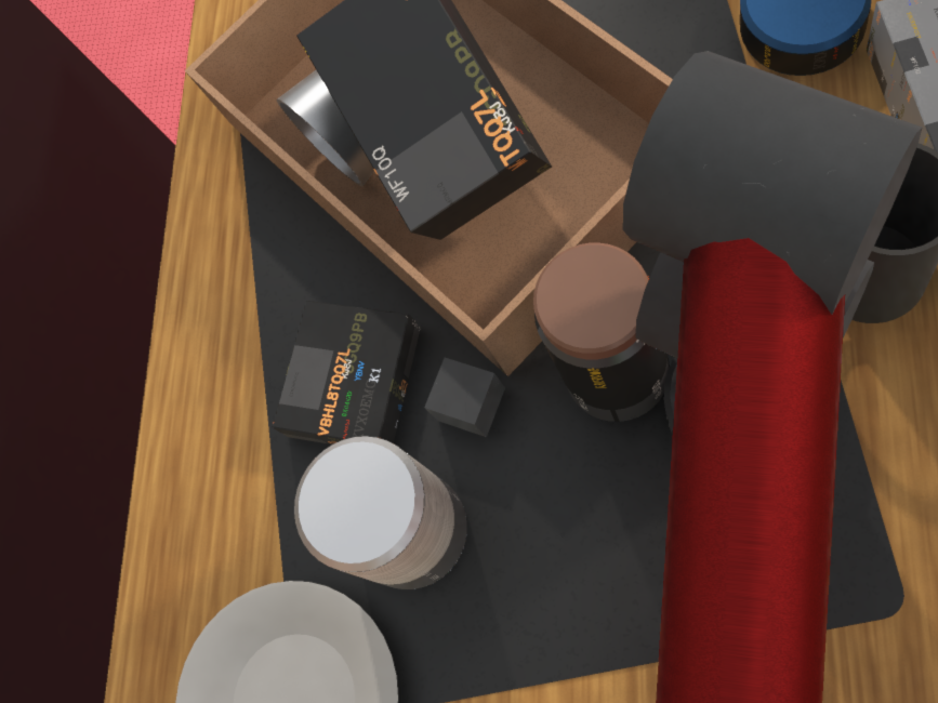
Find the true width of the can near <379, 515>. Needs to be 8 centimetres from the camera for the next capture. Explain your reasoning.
Depth ≈ 57.6 cm
Edges: (360, 577), (403, 450)
Size in pixels = √((403 - 360)² + (577 - 450)²) = 134 px
Focal length ≈ 1070 px
Real size = depth · size in pixels / focal length = 57.6 · 134 / 1070 = 7.2 cm
